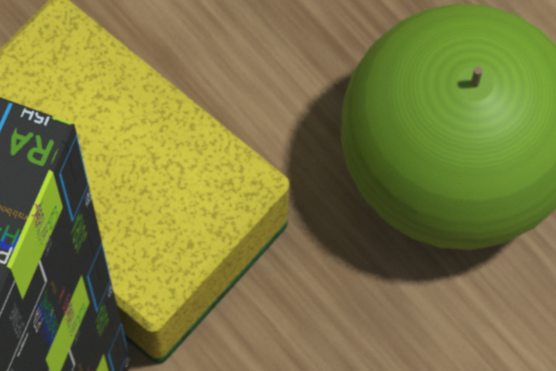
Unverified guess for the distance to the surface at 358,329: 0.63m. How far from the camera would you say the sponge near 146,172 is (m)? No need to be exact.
0.61
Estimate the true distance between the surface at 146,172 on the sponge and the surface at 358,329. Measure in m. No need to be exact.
0.09
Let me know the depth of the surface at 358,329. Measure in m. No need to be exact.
0.64
